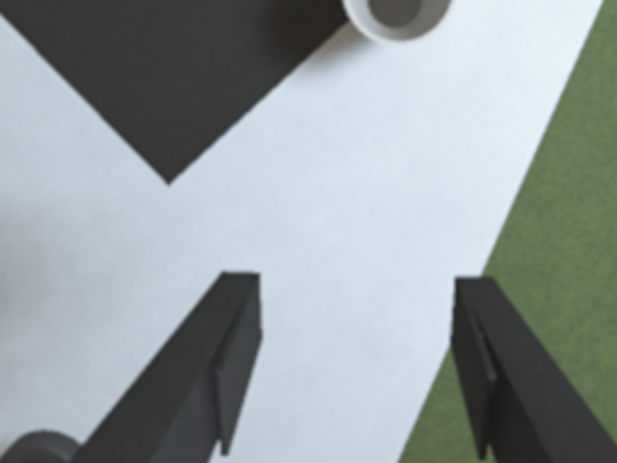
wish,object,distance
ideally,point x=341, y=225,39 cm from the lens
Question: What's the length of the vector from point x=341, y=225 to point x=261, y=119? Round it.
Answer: 12 cm

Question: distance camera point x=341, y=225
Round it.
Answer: 47 cm

